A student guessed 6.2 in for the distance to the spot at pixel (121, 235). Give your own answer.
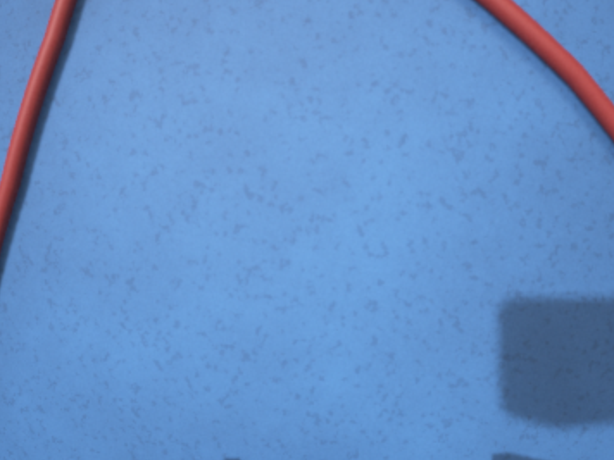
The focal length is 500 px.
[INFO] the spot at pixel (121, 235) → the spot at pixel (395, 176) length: 2.6 in
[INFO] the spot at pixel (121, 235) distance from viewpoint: 4.6 in
